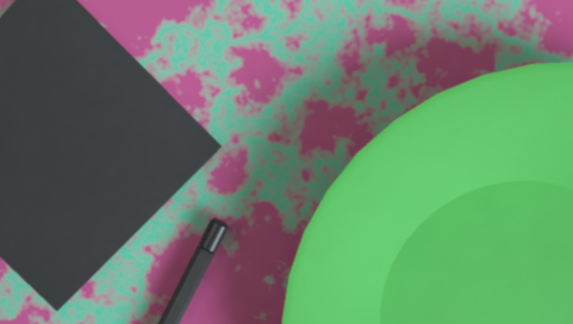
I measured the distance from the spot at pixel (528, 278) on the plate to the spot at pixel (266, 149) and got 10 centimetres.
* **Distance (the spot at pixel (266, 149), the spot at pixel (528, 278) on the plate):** 10 centimetres
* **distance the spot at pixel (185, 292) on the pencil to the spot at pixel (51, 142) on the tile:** 6.9 centimetres
